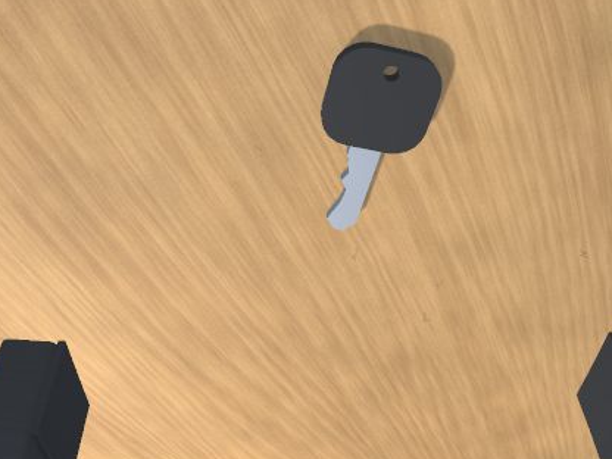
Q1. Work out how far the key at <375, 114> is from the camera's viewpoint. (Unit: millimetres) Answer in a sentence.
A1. I'd say 144 mm.

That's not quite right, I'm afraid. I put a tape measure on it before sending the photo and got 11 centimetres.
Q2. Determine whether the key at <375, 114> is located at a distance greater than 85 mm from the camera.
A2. Yes

